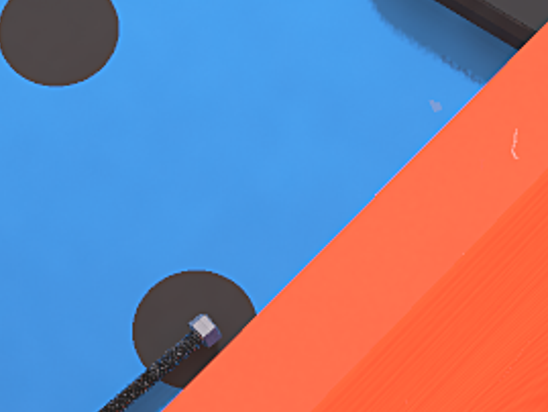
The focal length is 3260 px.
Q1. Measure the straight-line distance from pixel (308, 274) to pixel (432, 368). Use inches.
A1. 1.1 in

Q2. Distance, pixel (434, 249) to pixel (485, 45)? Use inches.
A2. About 9.8 in, straight-line.

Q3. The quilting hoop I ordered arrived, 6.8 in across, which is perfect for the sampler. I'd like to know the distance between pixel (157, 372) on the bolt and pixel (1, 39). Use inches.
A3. It comes to 2.6 in.

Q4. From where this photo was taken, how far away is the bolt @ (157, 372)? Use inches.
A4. Its depth is about 20.9 in.

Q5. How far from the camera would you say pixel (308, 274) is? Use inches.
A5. I'd estimate 12 in.

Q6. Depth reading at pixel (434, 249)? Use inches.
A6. Estimated at 12.1 in.

